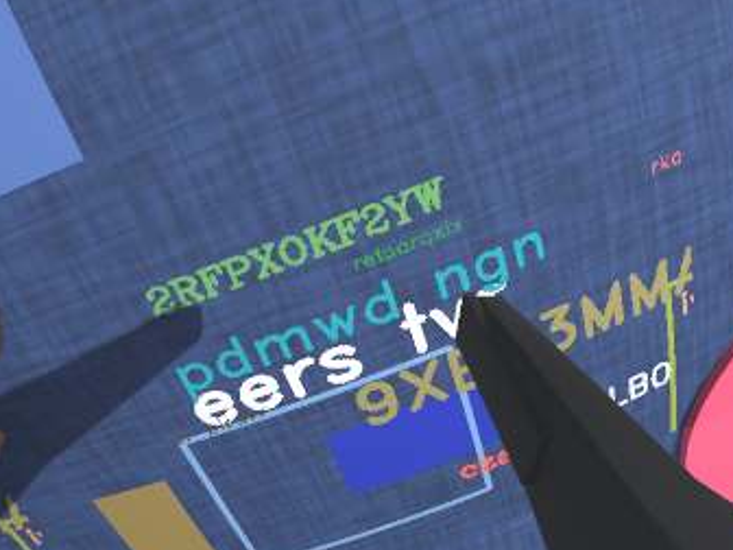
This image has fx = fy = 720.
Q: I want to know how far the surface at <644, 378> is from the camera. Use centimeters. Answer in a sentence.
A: The surface at <644, 378> sits 21.4 cm from the camera.
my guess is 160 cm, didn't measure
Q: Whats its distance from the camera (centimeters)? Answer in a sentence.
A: The range from the camera to the surface at <644, 378> is 21.4 cm.
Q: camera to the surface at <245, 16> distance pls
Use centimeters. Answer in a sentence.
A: The distance between the lens and the surface at <245, 16> is 13.9 cm.
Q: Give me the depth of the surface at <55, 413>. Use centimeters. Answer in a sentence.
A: Along the camera's viewing axis, the surface at <55, 413> is 17.8 cm out.
